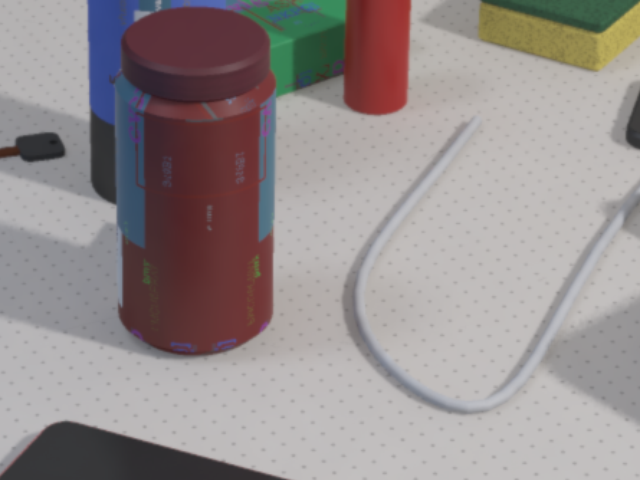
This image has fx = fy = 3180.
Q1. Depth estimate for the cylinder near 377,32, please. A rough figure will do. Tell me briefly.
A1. About 5 feet from the camera.

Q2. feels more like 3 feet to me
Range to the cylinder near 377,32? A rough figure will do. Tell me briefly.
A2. Roughly 5 feet from the viewpoint.

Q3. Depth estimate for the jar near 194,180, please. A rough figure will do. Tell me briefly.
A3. Looks like 4 feet.

